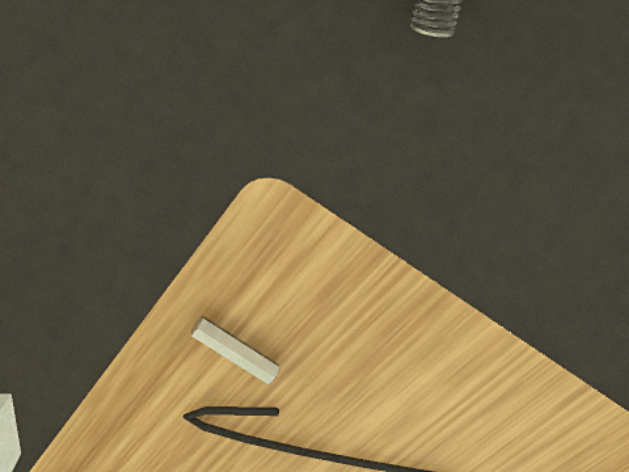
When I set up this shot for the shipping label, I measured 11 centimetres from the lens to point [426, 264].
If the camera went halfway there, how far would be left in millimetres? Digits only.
55
